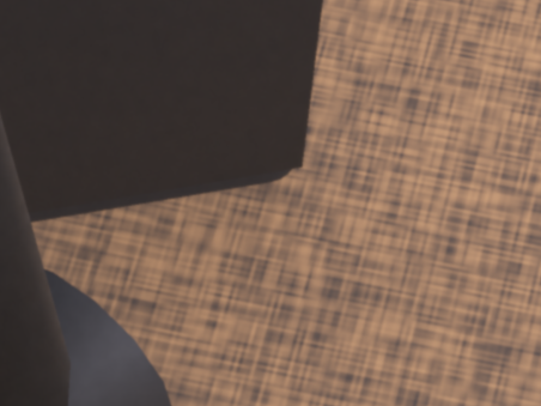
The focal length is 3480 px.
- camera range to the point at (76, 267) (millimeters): 1006
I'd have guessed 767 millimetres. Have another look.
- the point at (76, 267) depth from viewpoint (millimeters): 1006
